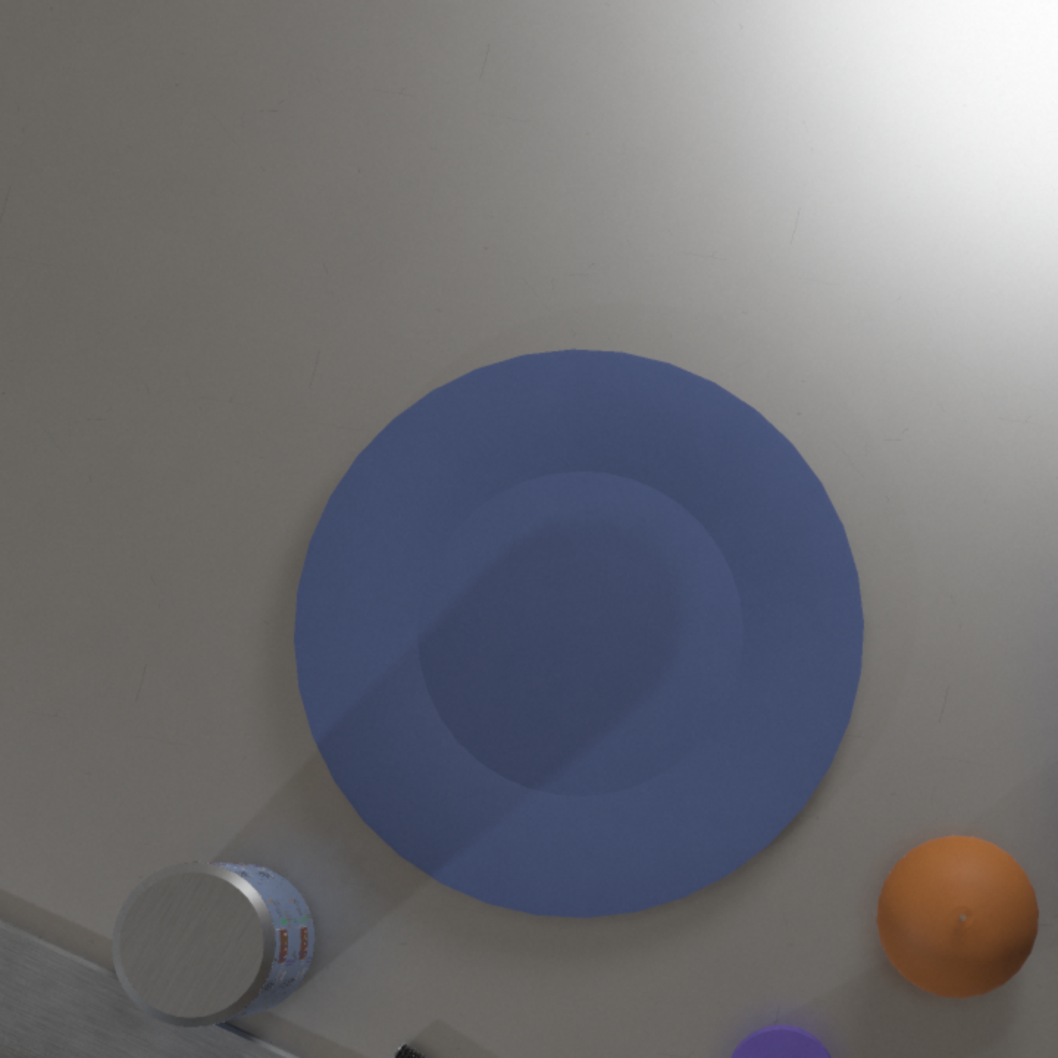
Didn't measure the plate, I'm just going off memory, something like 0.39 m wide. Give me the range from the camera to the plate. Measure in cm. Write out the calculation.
Actual size ≈ 24.8 cm
Endpoints: (325, 760), (832, 506)
Apparent size = sqrt((832 - 325)^2 + (760 - 506)^2) = 567 px
Focal length ≈ 3320 px
Distance from the camera = focal length * actual size / apparent size = 3320 * 24.8 / 567 = 145.2 cm
